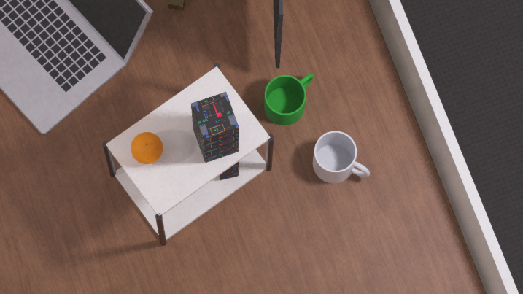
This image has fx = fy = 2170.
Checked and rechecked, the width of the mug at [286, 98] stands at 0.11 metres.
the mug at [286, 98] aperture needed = 0.11 metres.
